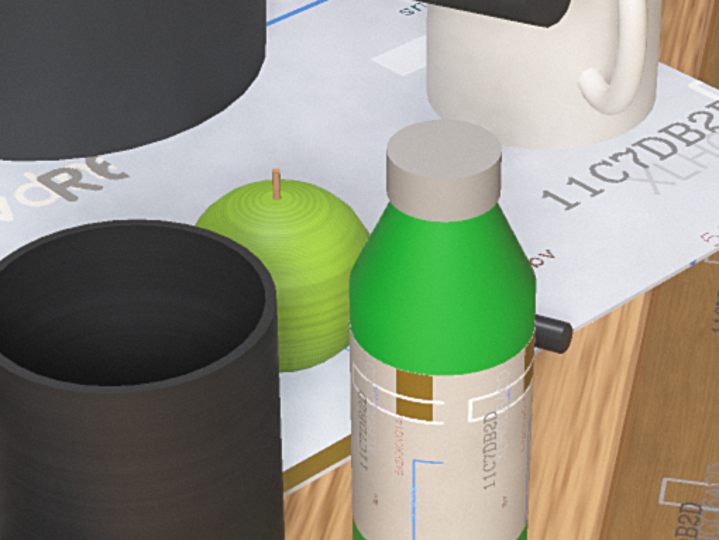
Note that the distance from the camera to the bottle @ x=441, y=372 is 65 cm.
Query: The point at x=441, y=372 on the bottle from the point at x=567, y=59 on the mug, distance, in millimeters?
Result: 256 millimetres
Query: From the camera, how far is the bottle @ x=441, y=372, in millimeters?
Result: 650 millimetres
